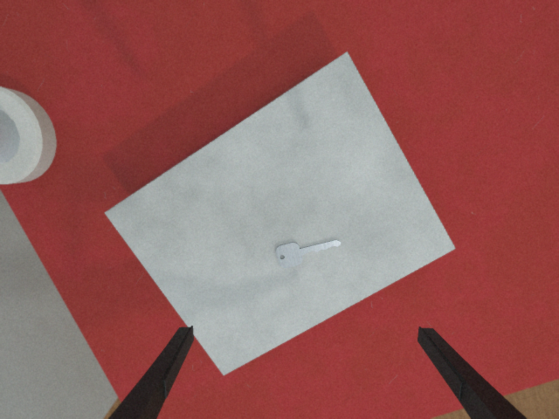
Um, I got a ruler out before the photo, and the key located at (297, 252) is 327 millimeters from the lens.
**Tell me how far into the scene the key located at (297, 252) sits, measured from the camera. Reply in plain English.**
Measured from the camera, the key located at (297, 252) is 327 millimeters away.

